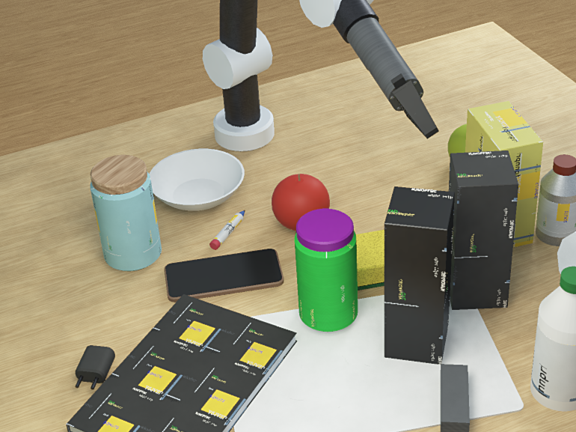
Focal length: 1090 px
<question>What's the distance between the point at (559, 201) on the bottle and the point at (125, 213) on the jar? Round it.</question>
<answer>0.6 m.</answer>
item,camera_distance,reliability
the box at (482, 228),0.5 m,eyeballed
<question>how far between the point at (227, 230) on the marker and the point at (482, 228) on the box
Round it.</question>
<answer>0.4 m.</answer>
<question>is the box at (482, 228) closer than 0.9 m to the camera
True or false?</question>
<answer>False.</answer>
